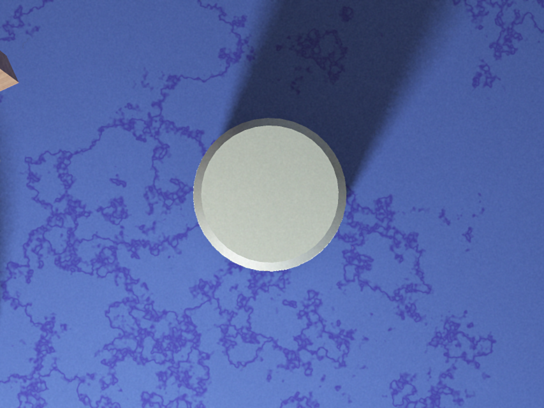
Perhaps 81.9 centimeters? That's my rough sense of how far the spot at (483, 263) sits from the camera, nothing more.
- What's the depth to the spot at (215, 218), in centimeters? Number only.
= 69.7
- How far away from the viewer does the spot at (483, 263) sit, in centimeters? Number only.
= 80.7
